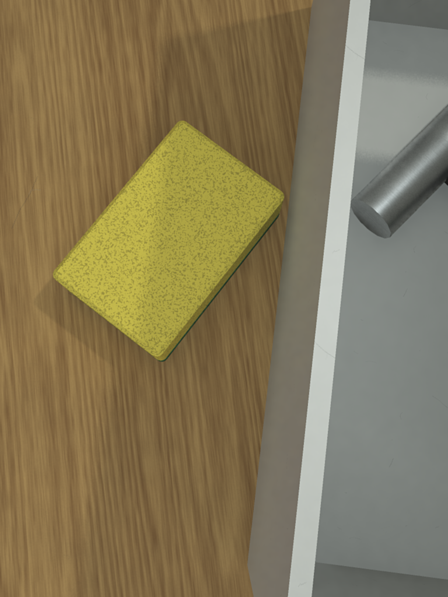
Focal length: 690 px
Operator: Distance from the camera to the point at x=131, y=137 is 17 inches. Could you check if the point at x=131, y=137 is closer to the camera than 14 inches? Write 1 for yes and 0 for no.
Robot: 0
